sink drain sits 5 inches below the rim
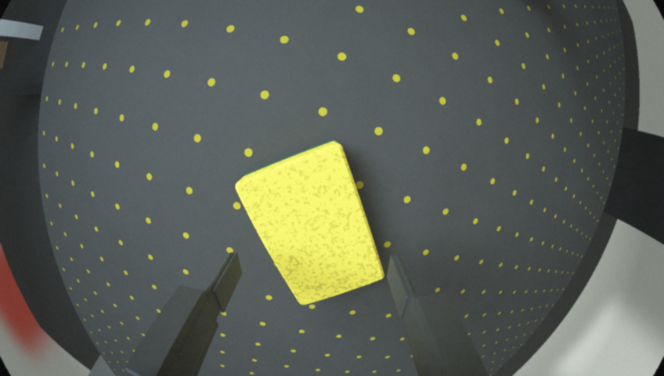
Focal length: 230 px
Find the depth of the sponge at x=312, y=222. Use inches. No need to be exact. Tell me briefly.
Depth: 6 inches.
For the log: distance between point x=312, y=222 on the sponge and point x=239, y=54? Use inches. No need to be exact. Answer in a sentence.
My estimate is 5 inches.
